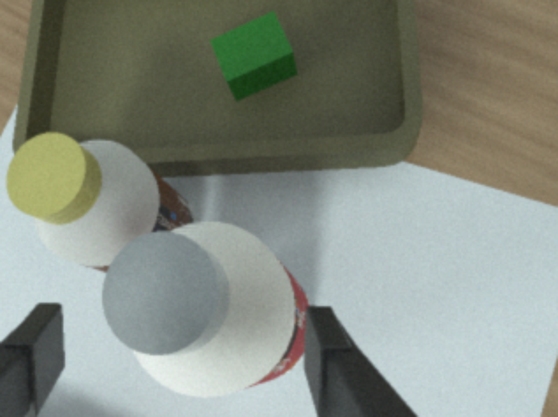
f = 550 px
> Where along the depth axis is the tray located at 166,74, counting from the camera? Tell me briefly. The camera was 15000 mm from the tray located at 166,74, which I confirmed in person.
About 304 mm, going by the photo. Is 15000 mm a typo?
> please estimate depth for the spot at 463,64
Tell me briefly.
Looks like 285 mm.
